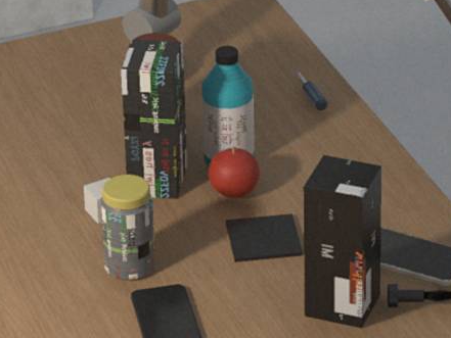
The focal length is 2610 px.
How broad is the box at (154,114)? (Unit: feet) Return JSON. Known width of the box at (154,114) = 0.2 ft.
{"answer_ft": 0.2}
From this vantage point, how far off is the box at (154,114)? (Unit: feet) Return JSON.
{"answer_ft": 8.4}
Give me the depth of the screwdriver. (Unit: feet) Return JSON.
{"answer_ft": 9}
